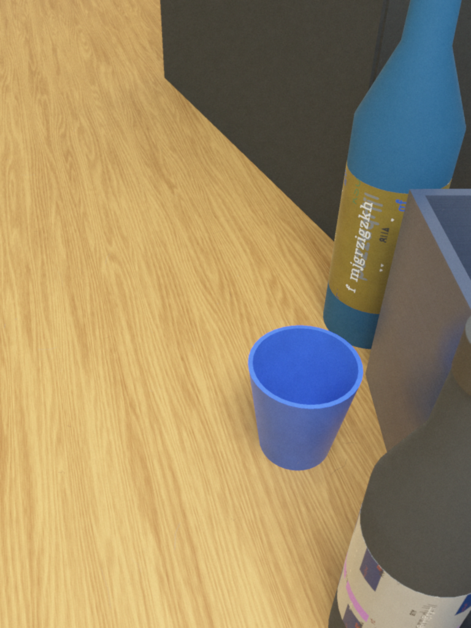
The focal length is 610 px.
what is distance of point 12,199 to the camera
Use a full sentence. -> The distance between the lens and point 12,199 is 68.3 cm.
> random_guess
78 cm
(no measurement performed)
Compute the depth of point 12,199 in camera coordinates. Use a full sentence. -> The distance between the lens and point 12,199 is 68.3 cm.
